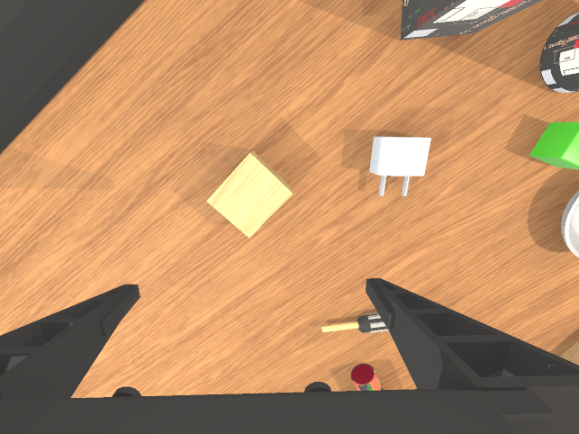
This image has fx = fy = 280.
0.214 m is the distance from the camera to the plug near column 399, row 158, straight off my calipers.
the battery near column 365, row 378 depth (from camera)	0.283 m
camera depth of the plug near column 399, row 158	0.214 m
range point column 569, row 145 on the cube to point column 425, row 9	0.149 m
